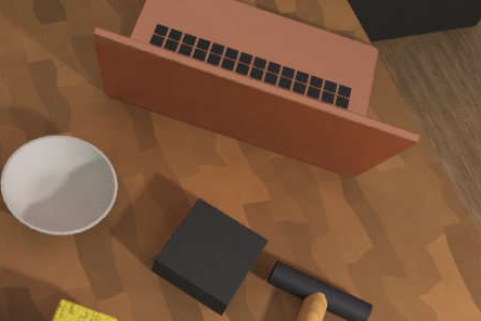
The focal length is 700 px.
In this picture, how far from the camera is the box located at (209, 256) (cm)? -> 73.7 centimetres
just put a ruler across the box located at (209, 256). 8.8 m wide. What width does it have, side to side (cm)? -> Roughly 8.8 centimetres. The 8.8 m figure must have the wrong number or unit.
